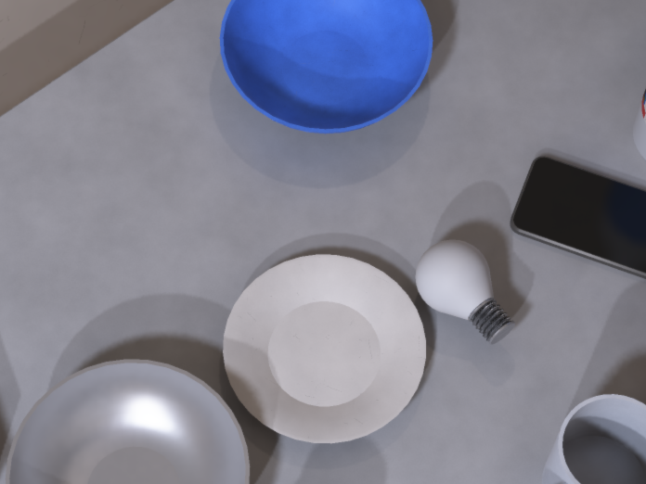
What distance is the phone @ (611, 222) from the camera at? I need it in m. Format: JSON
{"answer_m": 1.35}

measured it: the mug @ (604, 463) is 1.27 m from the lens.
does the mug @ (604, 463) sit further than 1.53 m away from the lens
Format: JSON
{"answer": false}

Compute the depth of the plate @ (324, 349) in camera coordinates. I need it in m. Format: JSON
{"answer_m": 1.31}

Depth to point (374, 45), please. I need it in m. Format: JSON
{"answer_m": 1.42}

